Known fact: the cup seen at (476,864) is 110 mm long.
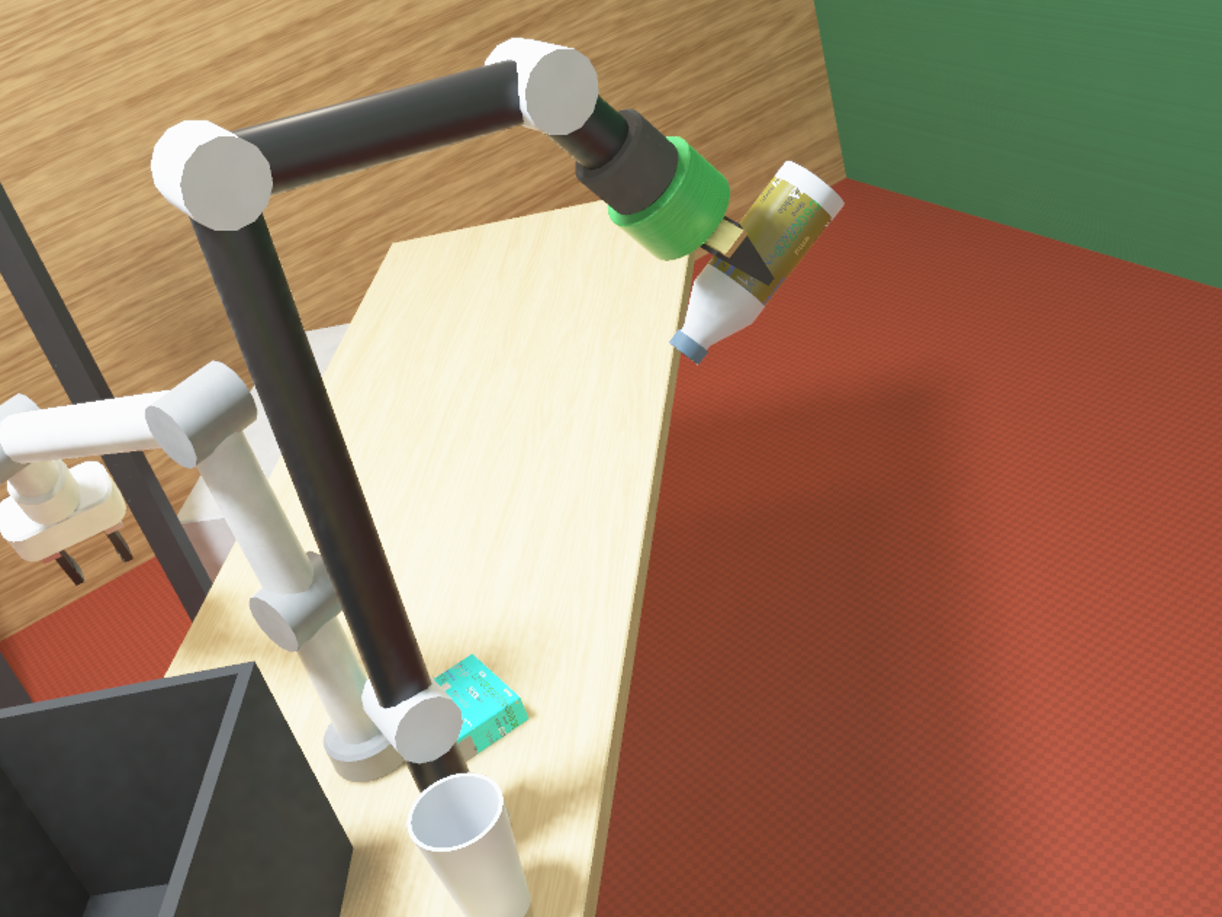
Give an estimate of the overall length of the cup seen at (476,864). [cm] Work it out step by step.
Physical size ≈ 11.0 cm (your figure)
No estimate is needed, so the answer is 11.0 cm.
